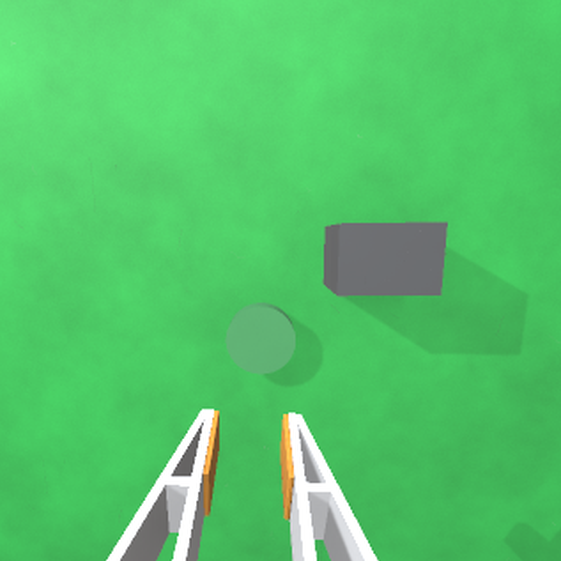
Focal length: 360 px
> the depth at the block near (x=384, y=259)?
Roughly 0.166 meters.
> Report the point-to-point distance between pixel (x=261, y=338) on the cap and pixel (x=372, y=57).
Close to 0.155 meters.
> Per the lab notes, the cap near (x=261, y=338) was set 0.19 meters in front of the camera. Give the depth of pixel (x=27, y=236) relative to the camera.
It's 0.19 meters away.
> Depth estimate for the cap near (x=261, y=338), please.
The camera is 0.19 meters from the cap near (x=261, y=338).
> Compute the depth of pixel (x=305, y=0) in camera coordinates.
0.186 meters from the camera.
